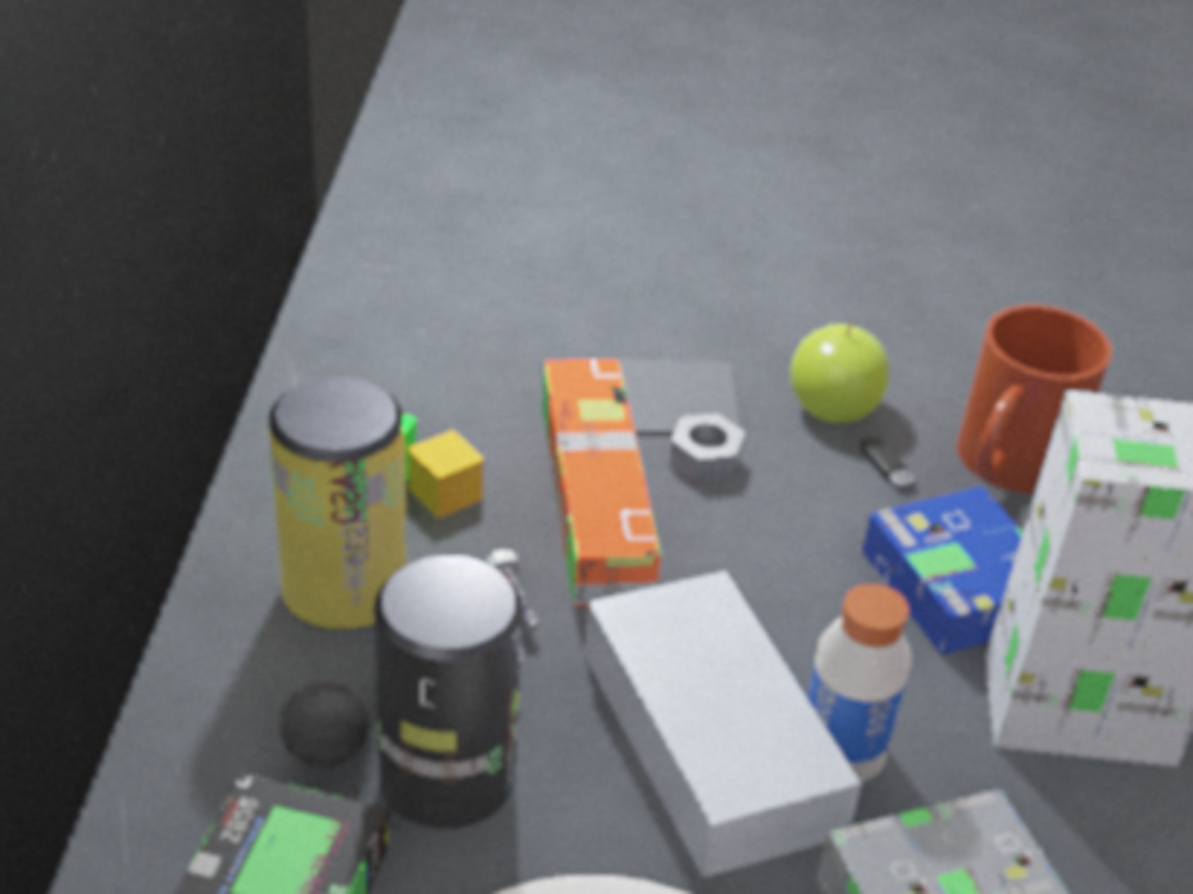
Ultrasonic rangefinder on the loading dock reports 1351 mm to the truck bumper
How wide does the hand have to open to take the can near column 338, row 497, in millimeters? 63 mm
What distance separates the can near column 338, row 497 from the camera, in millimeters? 875 mm
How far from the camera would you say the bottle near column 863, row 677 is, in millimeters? 845 mm
